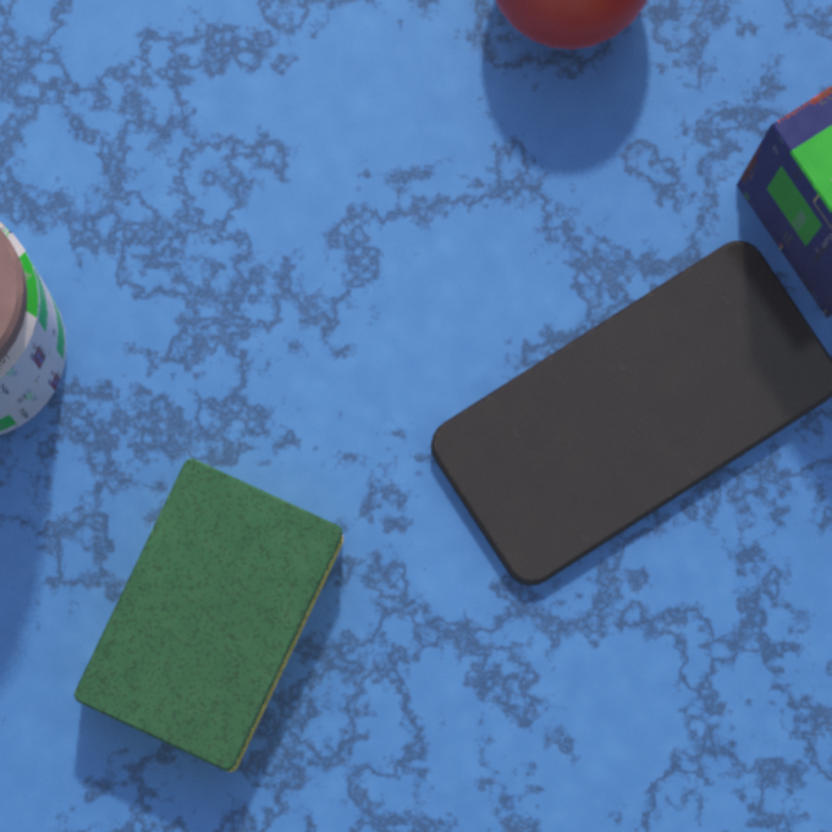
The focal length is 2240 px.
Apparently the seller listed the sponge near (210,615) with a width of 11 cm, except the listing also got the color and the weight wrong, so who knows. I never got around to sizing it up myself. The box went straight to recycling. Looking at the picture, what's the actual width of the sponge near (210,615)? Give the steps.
Distance: about 89.7 cm
Endpoints: (129, 576), (291, 652)
Size in the image = sqrt((291 - 129)^2 + (652 - 576)^2) = 179 px
Actual size = distance * size in the image / focal length = 89.7 * 179 / 2240 = 7.2 cm
